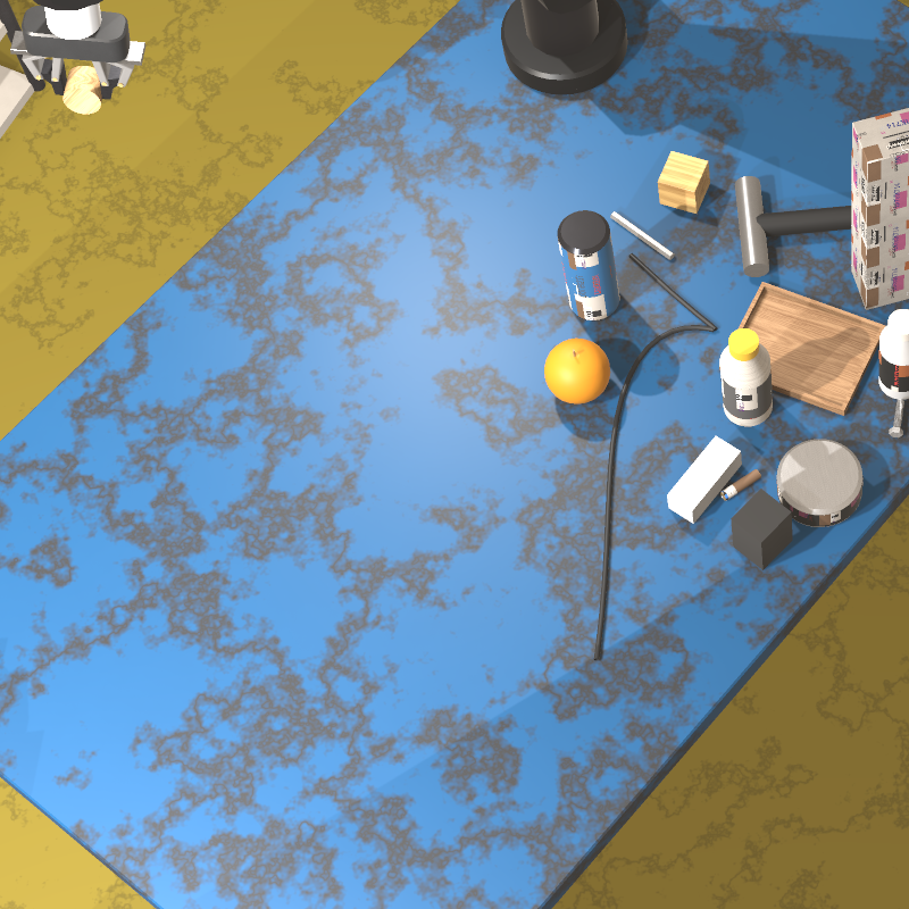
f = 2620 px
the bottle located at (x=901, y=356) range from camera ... 2.59 m.
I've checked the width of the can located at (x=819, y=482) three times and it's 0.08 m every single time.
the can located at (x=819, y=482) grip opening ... 0.08 m.
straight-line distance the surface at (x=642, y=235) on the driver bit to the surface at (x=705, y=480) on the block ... 0.3 m.
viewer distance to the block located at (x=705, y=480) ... 2.51 m.
